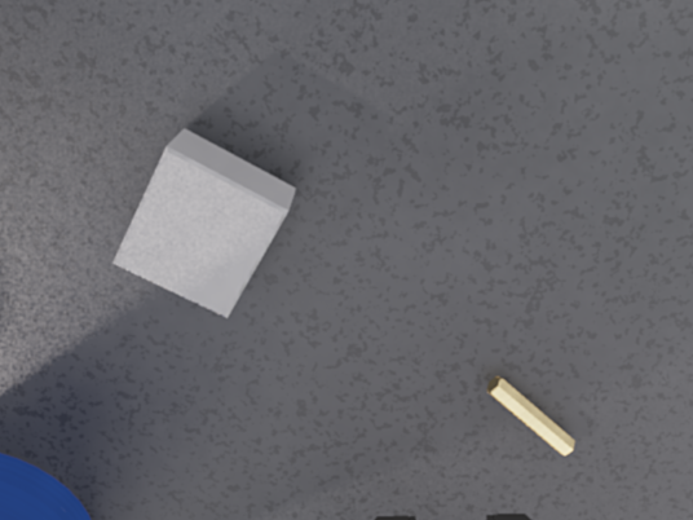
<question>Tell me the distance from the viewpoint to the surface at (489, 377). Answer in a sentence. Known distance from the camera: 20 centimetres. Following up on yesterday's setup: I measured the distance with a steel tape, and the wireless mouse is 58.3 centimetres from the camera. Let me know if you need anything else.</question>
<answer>The distance between the lens and the surface at (489, 377) is 20 centimetres.</answer>
